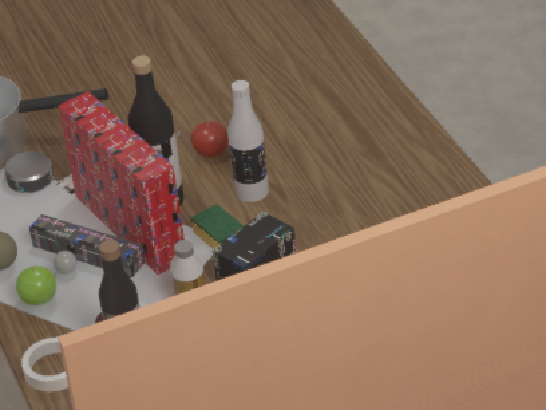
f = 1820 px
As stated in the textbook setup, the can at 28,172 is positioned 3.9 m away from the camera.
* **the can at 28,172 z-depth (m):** 3.9
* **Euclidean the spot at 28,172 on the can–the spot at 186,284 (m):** 0.6
